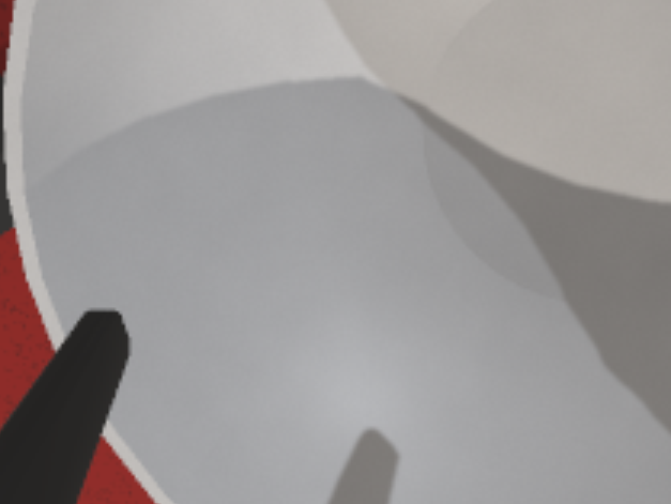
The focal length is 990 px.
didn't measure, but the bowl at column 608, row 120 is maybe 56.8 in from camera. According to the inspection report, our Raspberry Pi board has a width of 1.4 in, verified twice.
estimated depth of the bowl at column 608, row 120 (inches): 7.7
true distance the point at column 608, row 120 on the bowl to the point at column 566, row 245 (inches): 1.2
